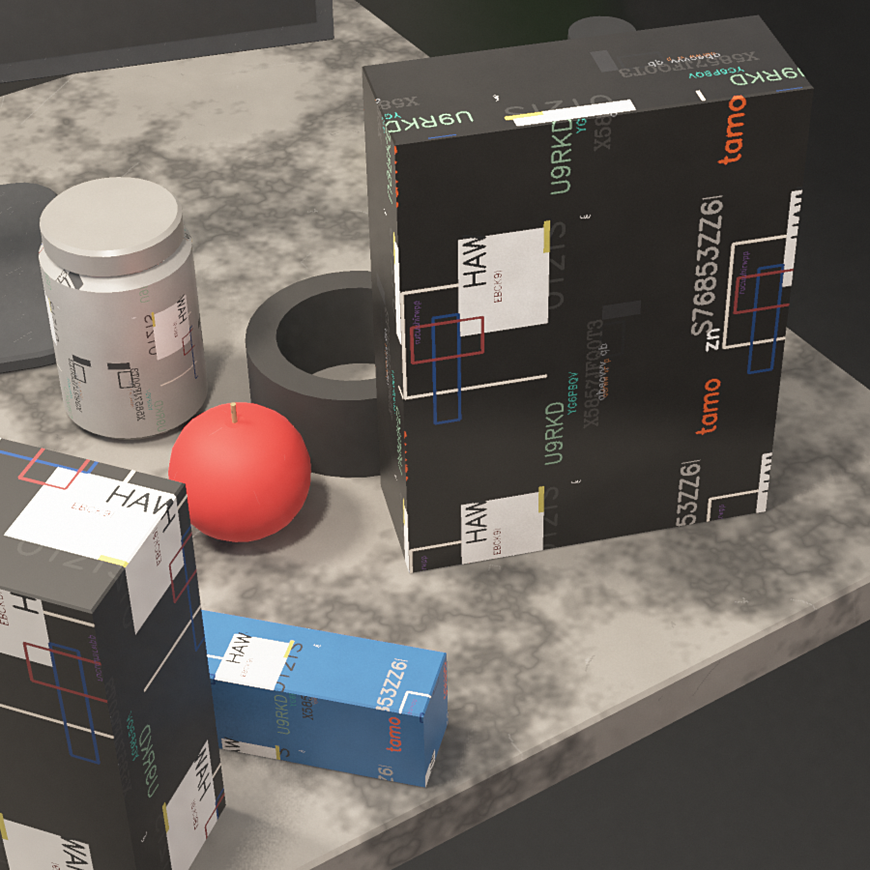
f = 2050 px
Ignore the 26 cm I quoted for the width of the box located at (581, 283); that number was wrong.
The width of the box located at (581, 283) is 18 cm.
